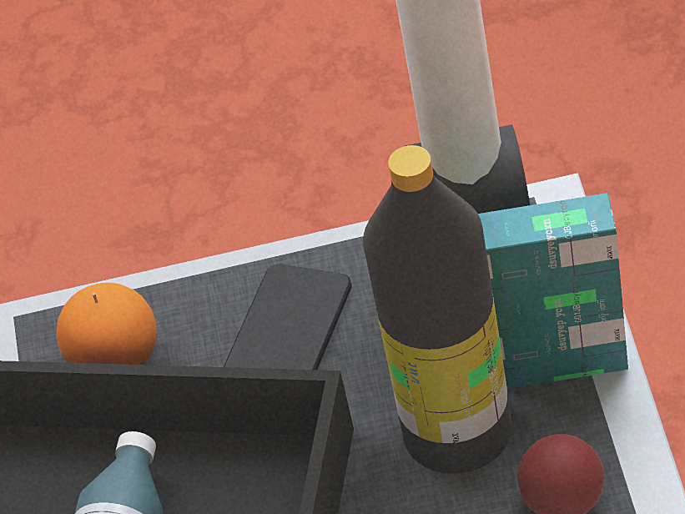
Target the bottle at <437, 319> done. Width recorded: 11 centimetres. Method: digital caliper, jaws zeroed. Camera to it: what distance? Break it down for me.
True span = 11.0 cm (as stated)
Opposite edges: (379, 320), (492, 297)
Apparent span = √((492 - 379)² + (320 - 297)²) = 115 px
Focal length ≈ 2460 px
Depth = focal length · true span / apparent span = 2460 · 11.0 / 115 = 235.3 cm
